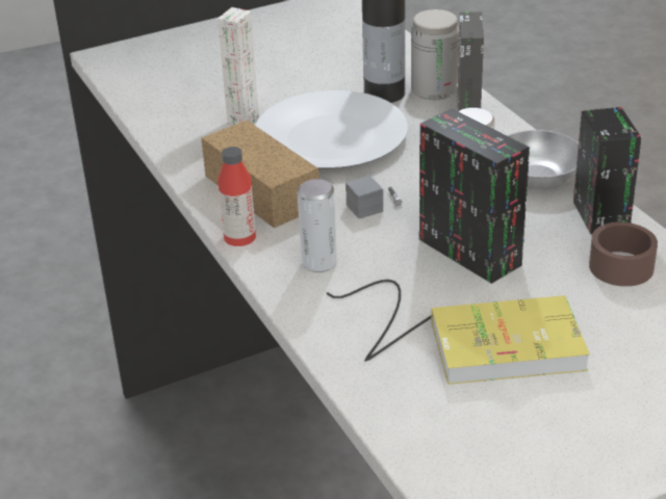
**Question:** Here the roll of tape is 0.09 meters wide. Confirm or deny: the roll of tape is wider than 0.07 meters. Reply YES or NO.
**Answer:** YES.

